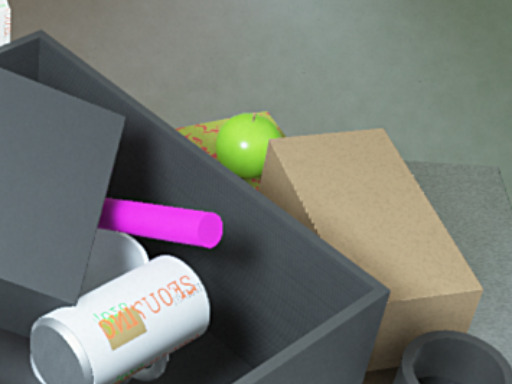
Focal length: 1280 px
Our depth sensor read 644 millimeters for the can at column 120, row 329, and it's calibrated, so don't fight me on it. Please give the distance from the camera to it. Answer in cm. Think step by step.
Distance ≈ 64.4 cm (as stated)
There's nothing to calculate: the depth is 64.4 cm.
